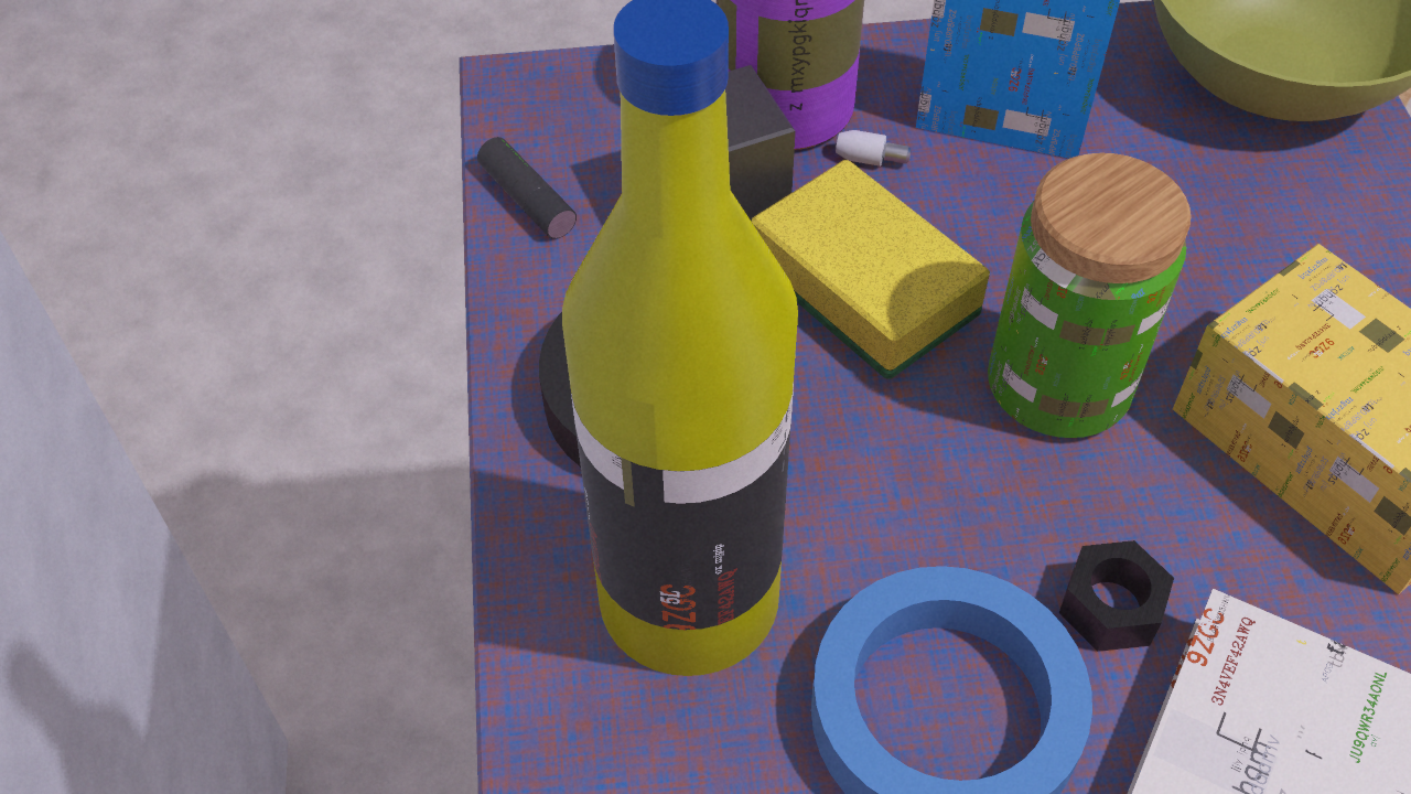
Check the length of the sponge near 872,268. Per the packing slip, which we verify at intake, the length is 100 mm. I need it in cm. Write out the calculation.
True span ≈ 10.0 cm, as given
No estimate is needed, so the answer is 10.0 cm.
